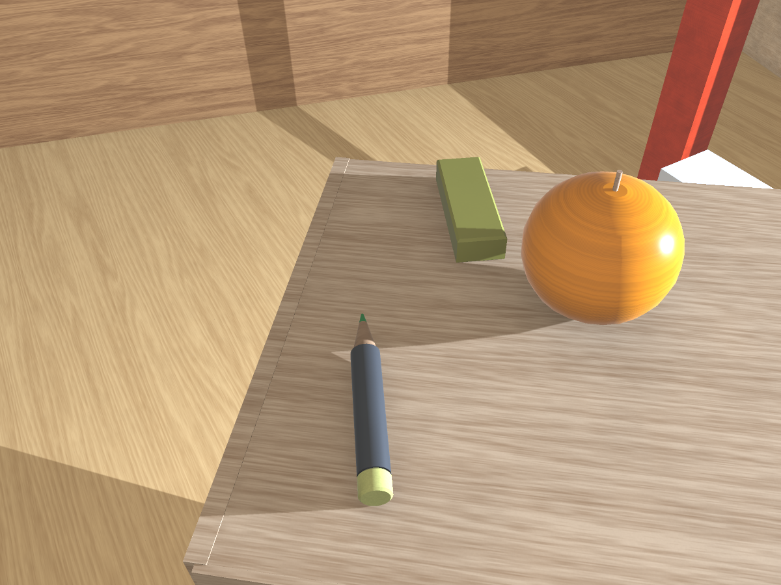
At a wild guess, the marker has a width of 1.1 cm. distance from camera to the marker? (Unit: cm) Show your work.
True span ≈ 1.4 cm
Edge pixels: (353, 410), (385, 409)
Apparent span = √((385 - 353)² + (410 - 409)²) = 32 px
Focal length ≈ 680 px
Depth = focal length × true span / apparent span = 680 × 1.4 / 32 = 29.7 cm
